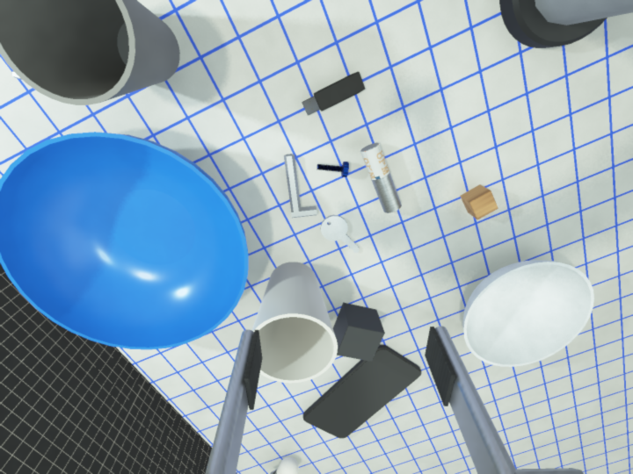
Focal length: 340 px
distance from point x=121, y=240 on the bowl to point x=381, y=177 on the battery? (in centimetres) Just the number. 25.9
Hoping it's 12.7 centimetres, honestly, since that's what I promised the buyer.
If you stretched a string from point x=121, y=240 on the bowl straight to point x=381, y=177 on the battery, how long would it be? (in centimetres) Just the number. 25.9
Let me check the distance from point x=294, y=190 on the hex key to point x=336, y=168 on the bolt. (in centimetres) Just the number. 4.3
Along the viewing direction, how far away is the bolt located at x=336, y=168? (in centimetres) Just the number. 30.7
